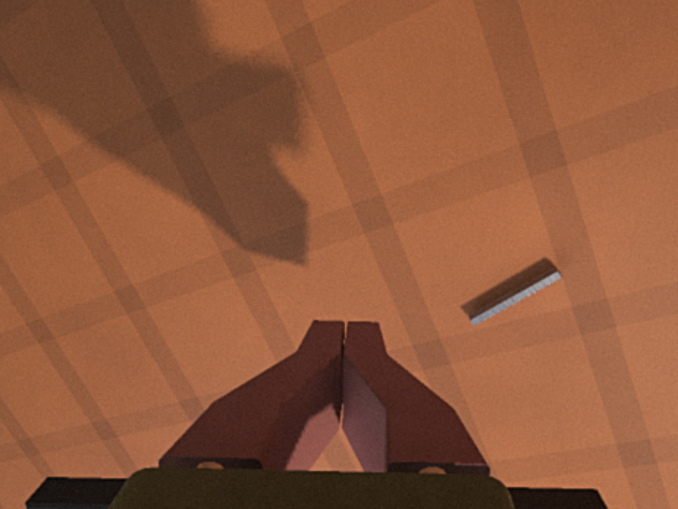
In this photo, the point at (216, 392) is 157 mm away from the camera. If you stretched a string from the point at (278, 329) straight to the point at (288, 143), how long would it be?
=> 57 mm
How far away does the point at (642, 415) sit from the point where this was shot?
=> 115 mm
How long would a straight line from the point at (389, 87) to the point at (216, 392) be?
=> 113 mm
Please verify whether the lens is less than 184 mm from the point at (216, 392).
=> yes
